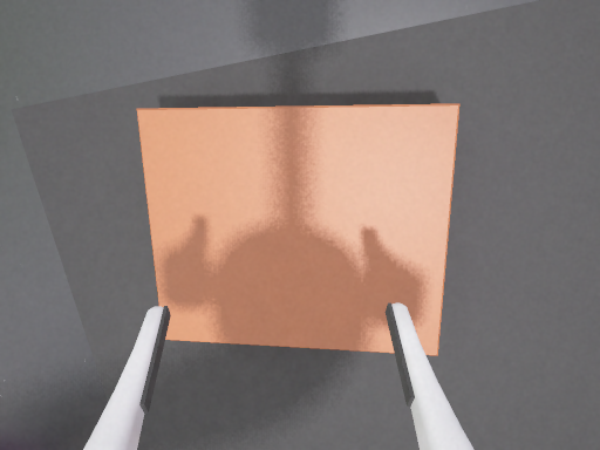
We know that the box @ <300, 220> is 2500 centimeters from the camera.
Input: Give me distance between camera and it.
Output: That 2500 centimeters doesn't fit this picture. I'd estimate 18.4 centimeters.
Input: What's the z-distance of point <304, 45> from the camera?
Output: 20 centimeters.
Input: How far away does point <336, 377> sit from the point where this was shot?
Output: 24.6 centimeters.
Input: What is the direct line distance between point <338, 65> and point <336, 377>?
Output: 17.6 centimeters.
